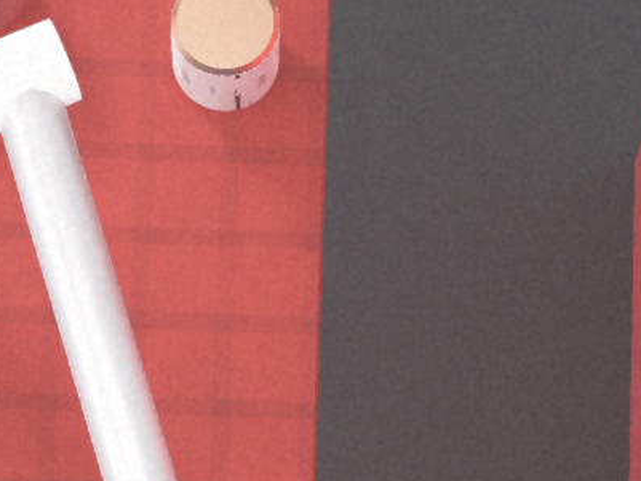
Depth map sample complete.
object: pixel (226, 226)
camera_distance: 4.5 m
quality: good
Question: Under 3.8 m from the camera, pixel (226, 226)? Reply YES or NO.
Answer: NO.

